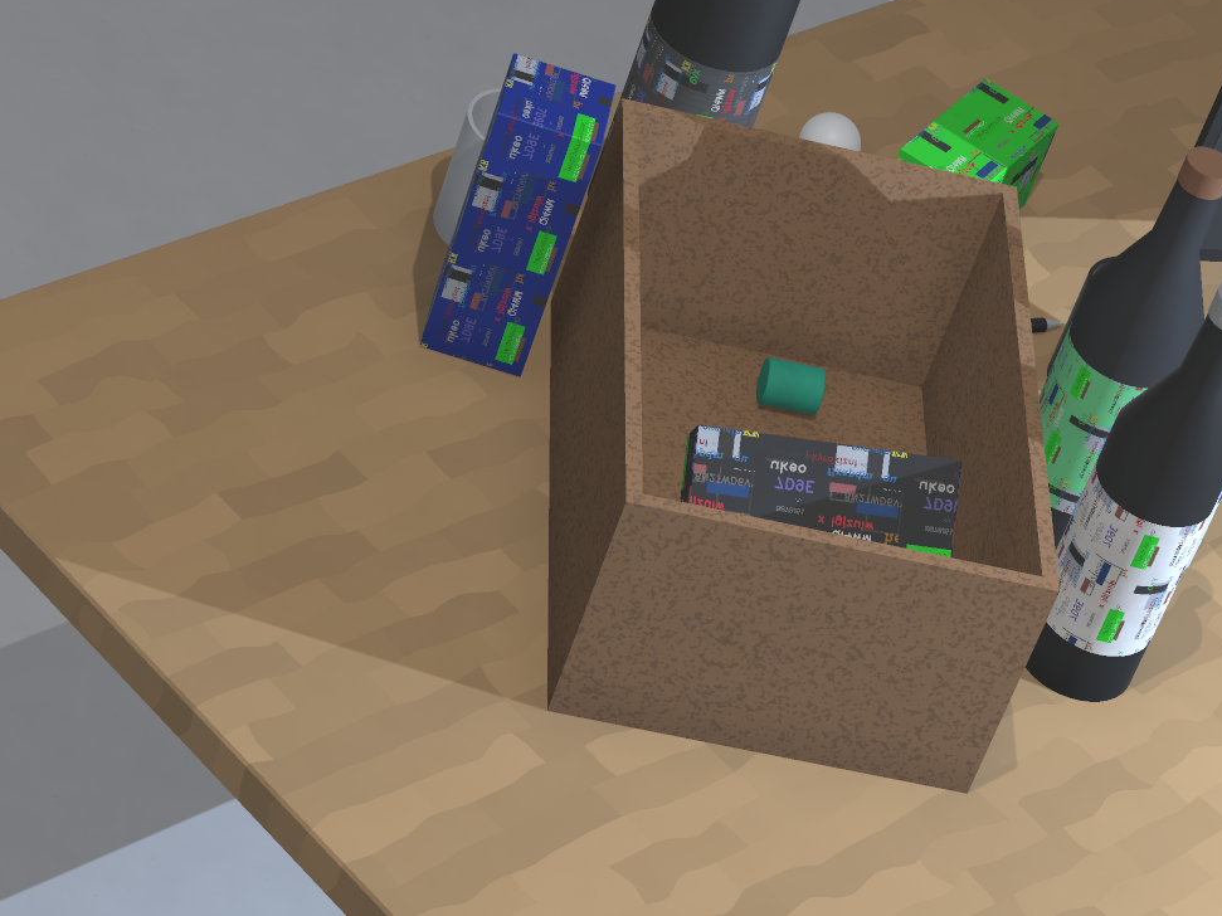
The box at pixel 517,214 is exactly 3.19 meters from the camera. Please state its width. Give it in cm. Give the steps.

Distance = 319.0 cm (as stated)
Edges: (466, 198), (570, 233)
Apparent size = √((570 − 466)² + (233 − 198)²) = 110 px
Focal length ≈ 5000 px
Physical size = distance × apparent size ÷ focal length = 319.0 × 110 ÷ 5000 = 7.0 cm
